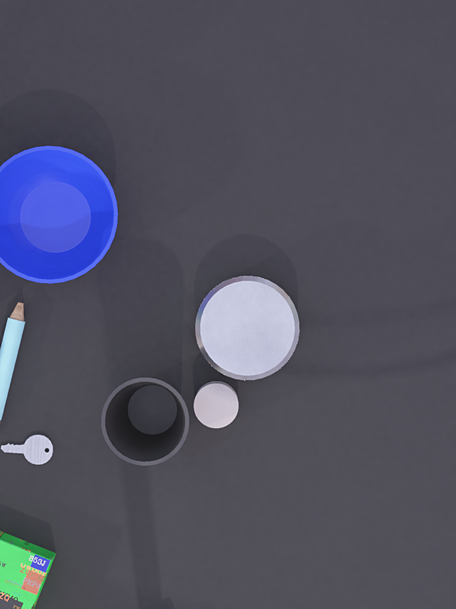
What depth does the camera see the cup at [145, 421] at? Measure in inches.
42.8 inches

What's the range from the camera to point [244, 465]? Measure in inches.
43 inches

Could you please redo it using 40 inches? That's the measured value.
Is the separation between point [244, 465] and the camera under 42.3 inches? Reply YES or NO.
YES

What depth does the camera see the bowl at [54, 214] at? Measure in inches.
39.8 inches

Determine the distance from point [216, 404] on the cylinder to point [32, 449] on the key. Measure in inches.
5.9 inches

